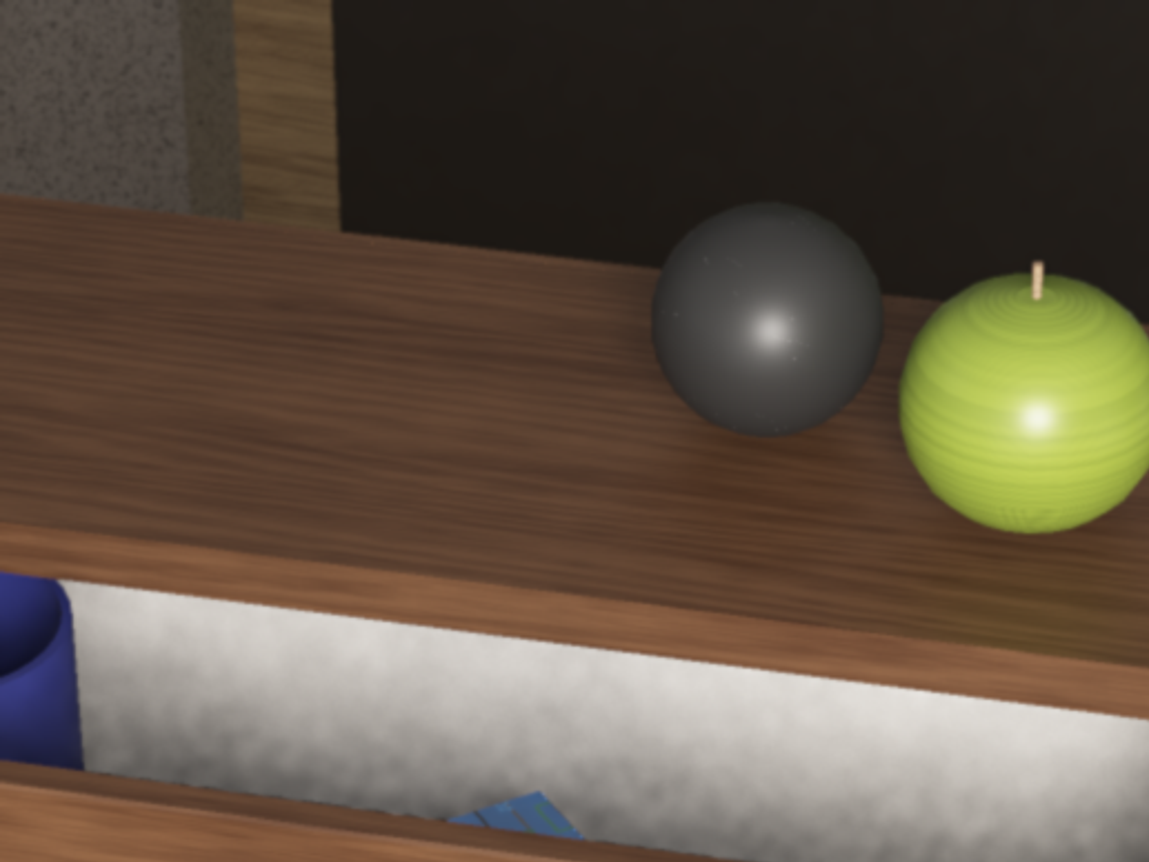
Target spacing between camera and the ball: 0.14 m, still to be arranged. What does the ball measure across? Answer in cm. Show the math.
Depth: about 144.5 cm
Endpoints: (685, 402), (850, 237)
Size in pixels = sqrt((850 - 685)^2 + (402 - 237)^2) = 233 px
Focal length: about 5110 px
Actual size = depth * size in pixels / focal length = 144.5 * 233 / 5110 = 6.6 cm
